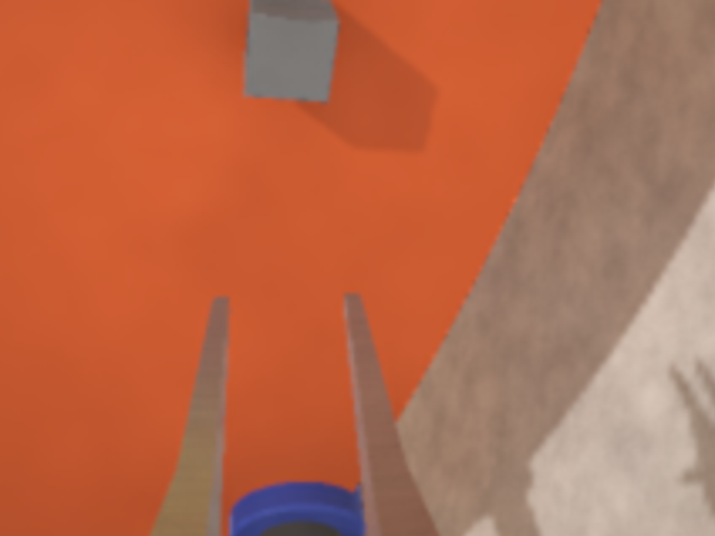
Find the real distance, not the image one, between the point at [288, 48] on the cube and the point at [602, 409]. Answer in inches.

21.1 inches

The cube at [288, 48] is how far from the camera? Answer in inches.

8.3 inches

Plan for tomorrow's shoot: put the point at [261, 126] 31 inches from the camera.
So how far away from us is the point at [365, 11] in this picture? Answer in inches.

9.2 inches

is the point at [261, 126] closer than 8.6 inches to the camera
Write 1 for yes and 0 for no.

0

